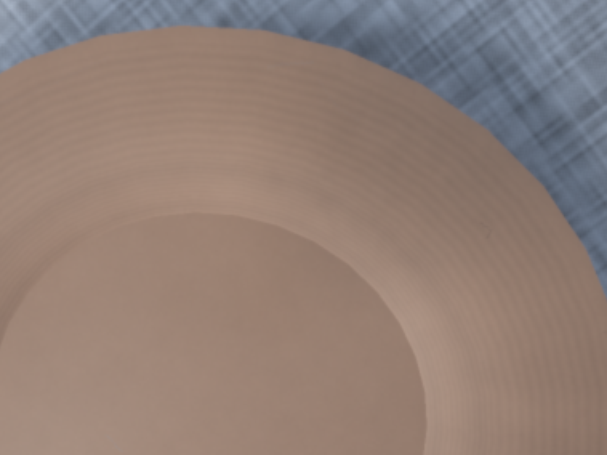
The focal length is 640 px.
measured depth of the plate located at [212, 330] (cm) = 16
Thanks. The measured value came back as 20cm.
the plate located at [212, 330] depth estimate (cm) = 20
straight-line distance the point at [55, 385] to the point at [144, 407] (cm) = 3
